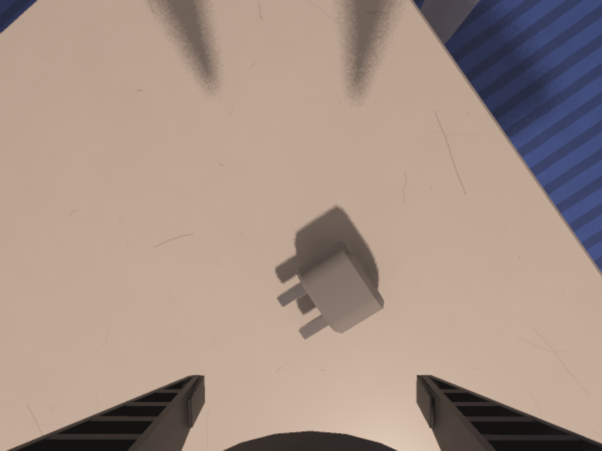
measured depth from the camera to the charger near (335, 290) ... 211 mm.
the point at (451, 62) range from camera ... 215 mm.
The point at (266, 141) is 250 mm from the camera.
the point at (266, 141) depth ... 250 mm.
